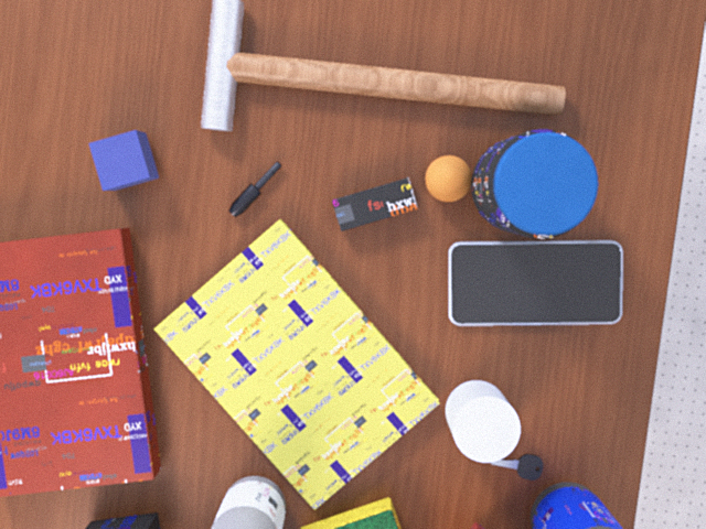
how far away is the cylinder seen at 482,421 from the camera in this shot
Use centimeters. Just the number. 82.4
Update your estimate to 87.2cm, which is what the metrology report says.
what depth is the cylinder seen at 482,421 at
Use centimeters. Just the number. 87.2
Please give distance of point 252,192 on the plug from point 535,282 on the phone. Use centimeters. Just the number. 27.6
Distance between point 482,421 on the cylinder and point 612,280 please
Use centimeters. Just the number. 18.6
